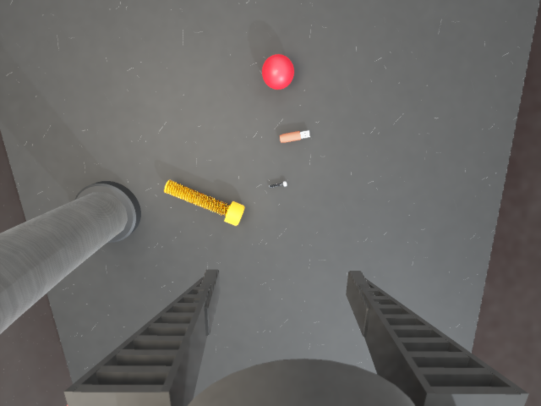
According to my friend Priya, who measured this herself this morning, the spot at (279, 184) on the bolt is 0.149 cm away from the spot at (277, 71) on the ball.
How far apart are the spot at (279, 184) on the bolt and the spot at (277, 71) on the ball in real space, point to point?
0.149 cm can't be right. It looks like about 0.149 m.

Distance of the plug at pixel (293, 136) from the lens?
Roughly 0.395 m.

